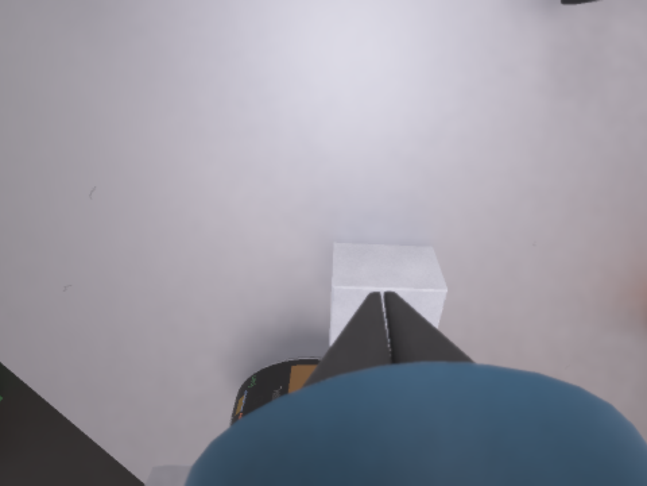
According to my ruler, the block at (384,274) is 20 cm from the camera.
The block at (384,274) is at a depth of 20 cm.
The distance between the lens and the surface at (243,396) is 27 cm.
